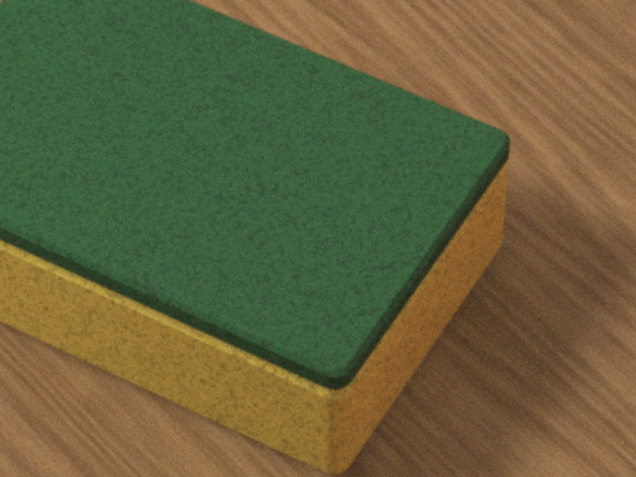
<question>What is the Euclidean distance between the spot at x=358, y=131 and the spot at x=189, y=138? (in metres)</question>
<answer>0.035</answer>
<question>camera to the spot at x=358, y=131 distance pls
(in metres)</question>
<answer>0.609</answer>
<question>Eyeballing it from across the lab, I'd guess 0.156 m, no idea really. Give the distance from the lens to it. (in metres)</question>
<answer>0.609</answer>
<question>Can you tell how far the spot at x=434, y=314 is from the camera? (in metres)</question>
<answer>0.607</answer>
